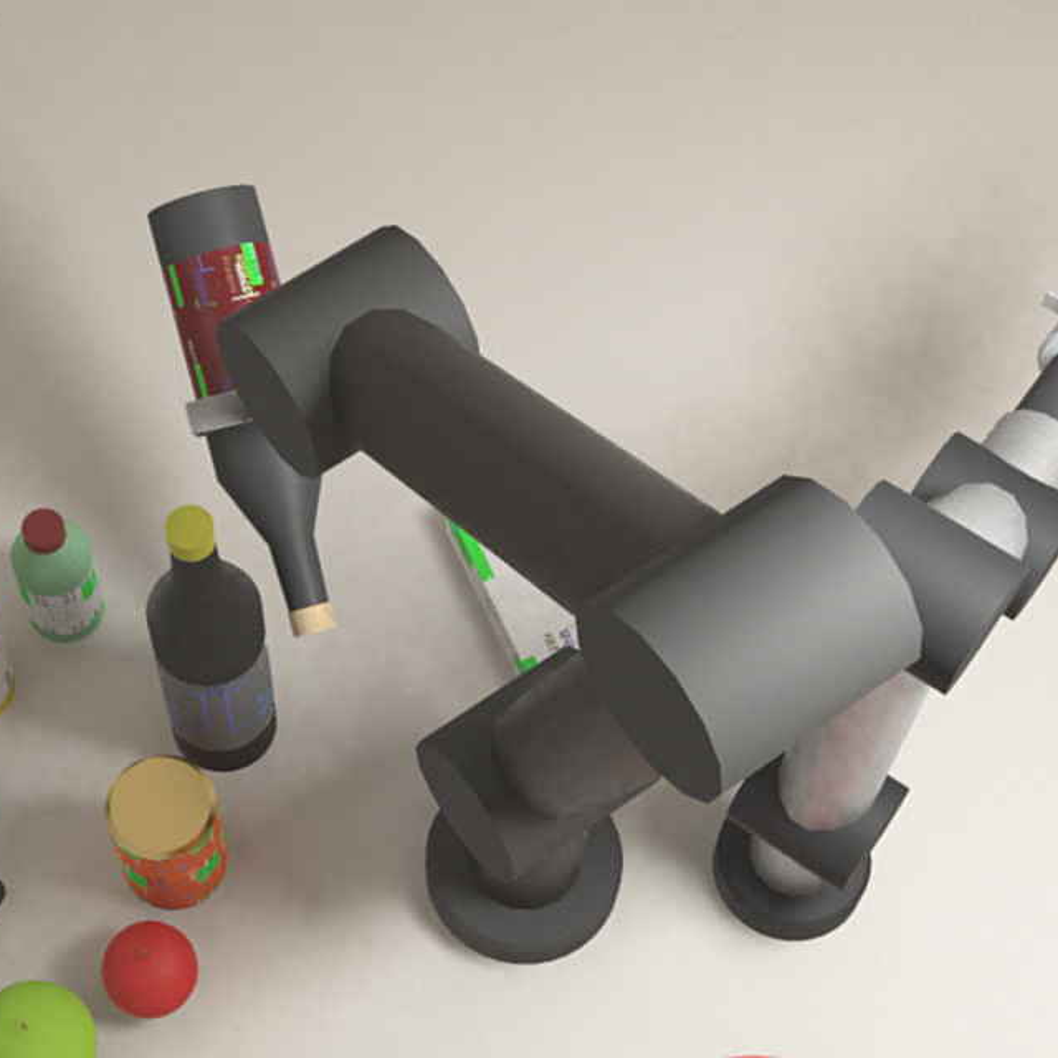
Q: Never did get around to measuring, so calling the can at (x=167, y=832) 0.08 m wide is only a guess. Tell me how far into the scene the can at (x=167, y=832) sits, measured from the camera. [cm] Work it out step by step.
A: Physical span ≈ 7.1 cm
Endpoints: (114, 843), (221, 821)
Span in the image = √((221 − 114)² + (843 − 821)²) = 109 px
Focal length ≈ 2250 px
Distance = focal length × physical span ÷ span in the image = 2250 × 7.1 ÷ 109 = 146.6 cm
